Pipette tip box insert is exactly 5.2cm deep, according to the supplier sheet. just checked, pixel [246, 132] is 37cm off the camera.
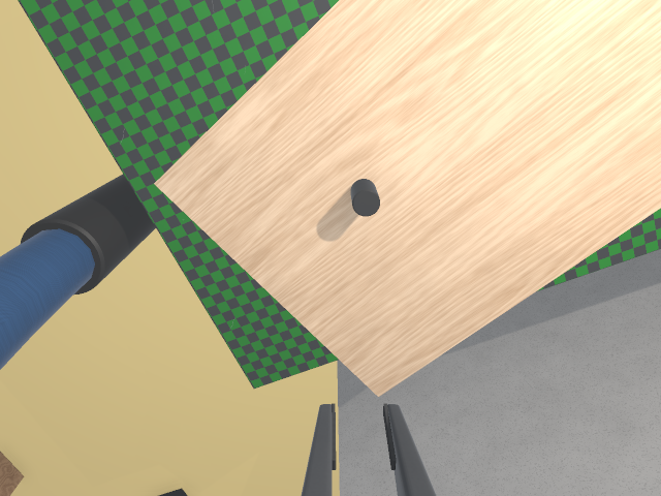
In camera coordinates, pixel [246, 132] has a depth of 37cm.
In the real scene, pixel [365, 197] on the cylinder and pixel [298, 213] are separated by 7cm, point to point.
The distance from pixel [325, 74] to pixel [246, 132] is 7.9cm.
